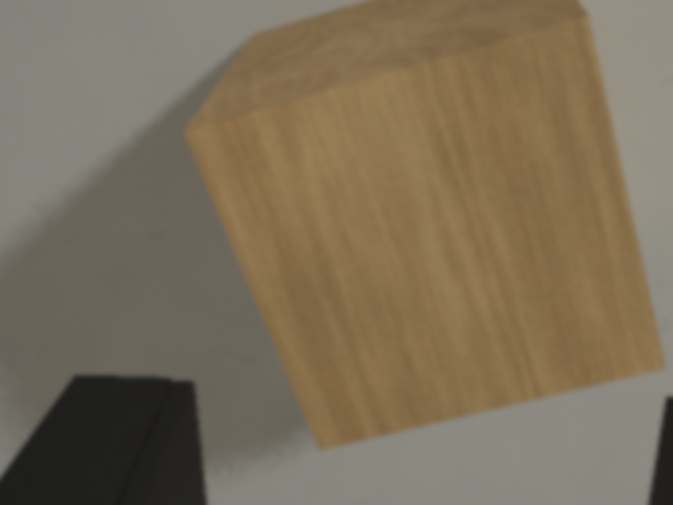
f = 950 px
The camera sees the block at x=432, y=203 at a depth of 10 centimetres.
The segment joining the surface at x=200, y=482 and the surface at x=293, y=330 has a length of 2 centimetres.
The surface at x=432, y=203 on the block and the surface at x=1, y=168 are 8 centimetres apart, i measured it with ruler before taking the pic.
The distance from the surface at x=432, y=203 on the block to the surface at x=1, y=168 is 8 centimetres.
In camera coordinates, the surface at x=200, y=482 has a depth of 9 centimetres.
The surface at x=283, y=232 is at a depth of 10 centimetres.
